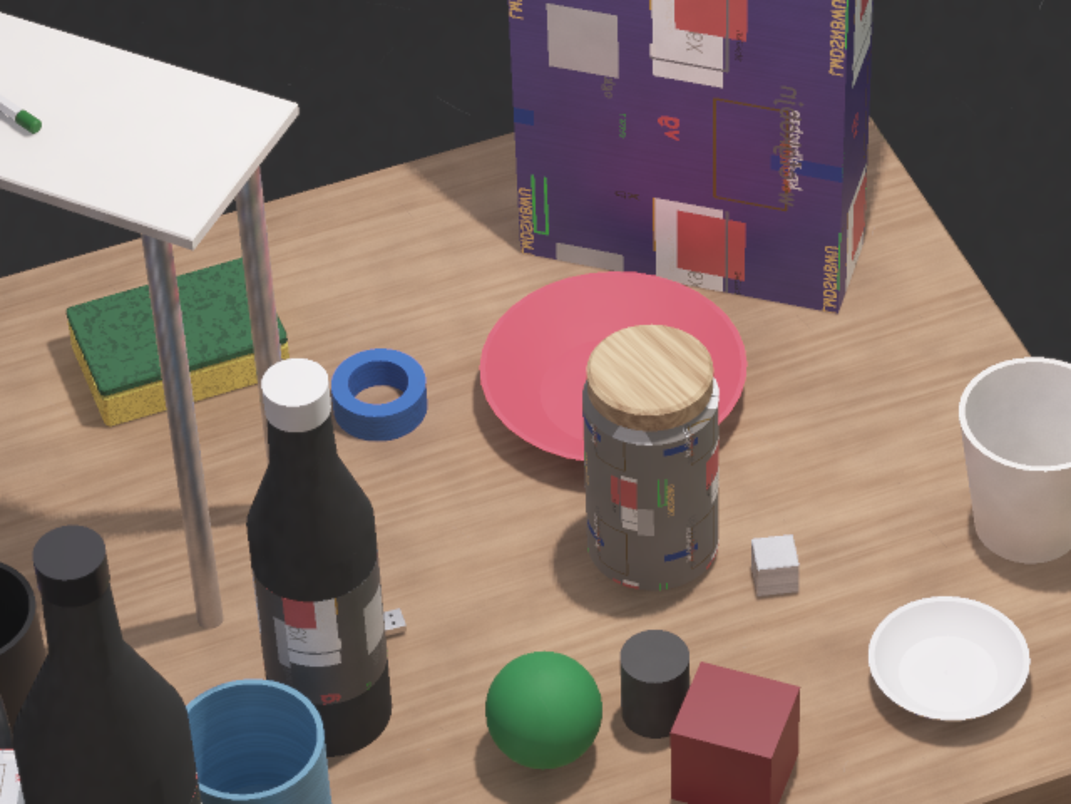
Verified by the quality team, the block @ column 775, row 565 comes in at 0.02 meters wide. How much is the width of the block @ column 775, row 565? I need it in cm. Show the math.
True size = 2.0 cm (from the question)
Answer: 2.0 cm
